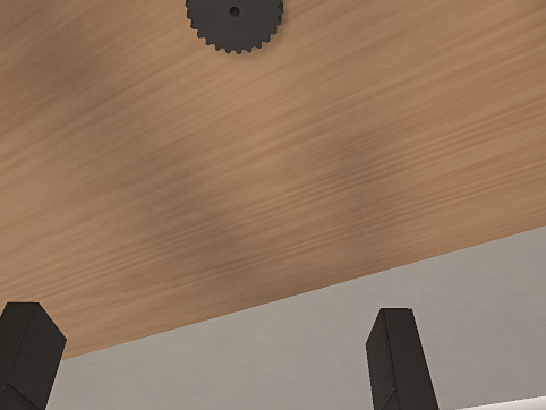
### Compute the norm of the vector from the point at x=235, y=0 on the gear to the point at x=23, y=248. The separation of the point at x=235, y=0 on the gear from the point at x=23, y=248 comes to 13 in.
13 in

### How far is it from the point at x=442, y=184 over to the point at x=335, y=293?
about 80.2 in

